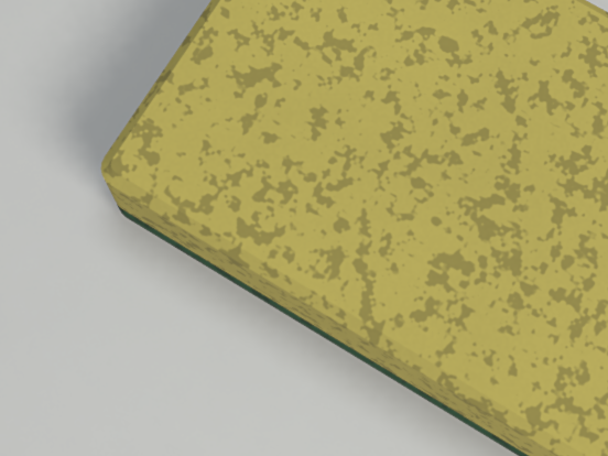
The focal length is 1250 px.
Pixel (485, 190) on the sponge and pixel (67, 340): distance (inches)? 3.3 inches
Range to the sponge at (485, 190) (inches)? 8.5 inches
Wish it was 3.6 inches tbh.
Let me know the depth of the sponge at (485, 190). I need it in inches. 8.5 inches
